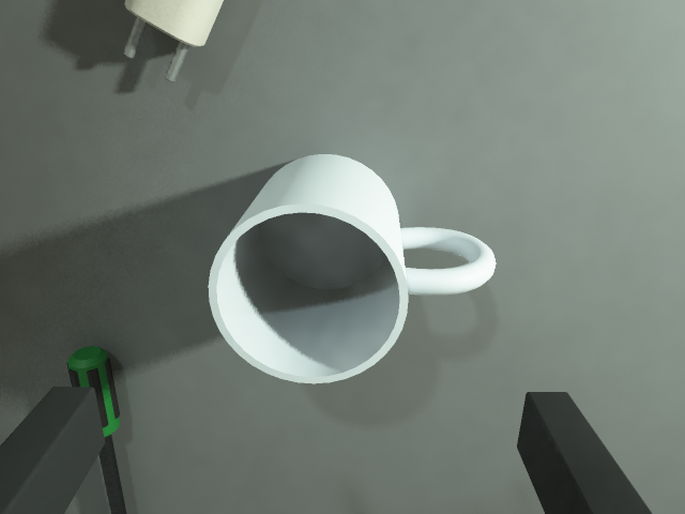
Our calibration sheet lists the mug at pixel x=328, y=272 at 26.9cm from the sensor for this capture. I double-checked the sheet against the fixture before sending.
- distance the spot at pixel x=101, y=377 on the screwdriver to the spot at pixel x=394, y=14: 23.4cm
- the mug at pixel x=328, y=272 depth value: 26.9cm
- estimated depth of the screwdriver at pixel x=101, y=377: 28.8cm
